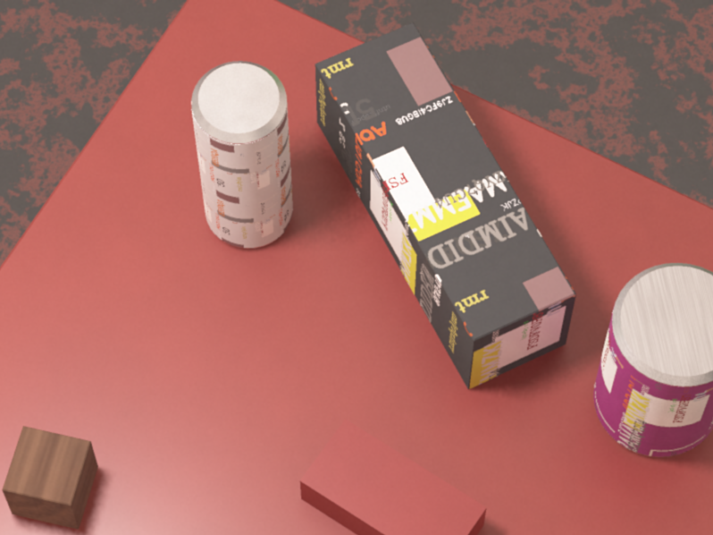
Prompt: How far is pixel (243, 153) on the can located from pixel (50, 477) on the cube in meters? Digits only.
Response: 0.21

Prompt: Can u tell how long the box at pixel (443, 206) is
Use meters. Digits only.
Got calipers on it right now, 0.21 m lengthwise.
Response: 0.21

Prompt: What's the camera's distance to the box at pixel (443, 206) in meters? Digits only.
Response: 1.23

